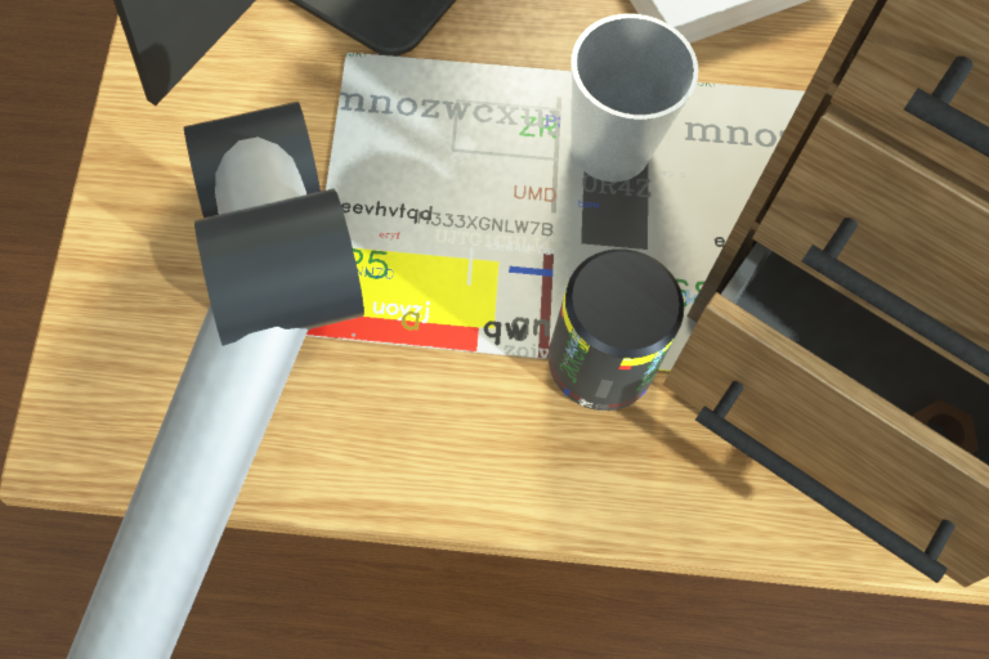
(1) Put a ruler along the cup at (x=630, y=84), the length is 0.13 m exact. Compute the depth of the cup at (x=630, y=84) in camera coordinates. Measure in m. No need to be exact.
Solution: ~0.99 m
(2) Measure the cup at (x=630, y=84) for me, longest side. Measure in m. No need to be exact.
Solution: 0.13 m
